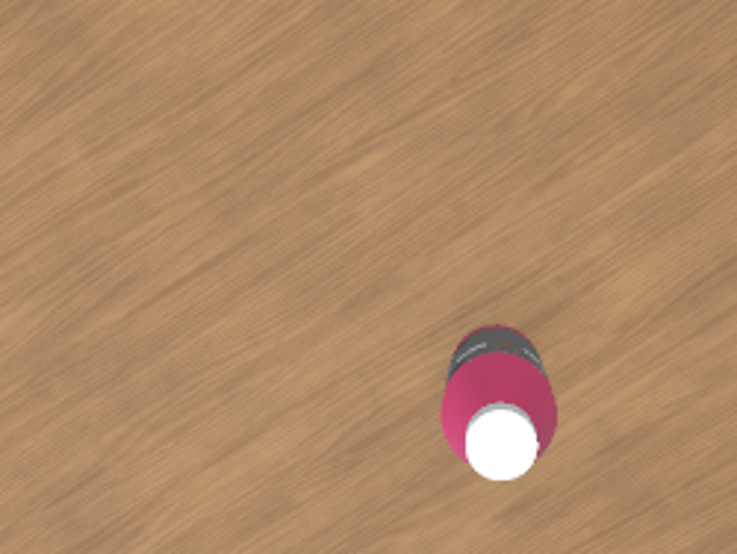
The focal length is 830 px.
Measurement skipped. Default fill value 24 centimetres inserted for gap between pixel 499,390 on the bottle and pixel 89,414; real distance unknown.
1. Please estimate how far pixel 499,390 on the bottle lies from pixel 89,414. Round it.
29 centimetres
